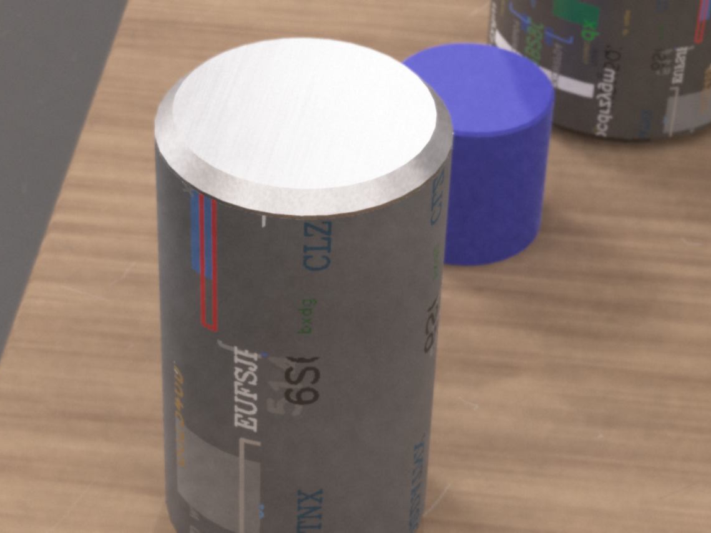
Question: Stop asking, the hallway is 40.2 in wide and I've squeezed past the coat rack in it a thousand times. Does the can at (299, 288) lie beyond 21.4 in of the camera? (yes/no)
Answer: No.

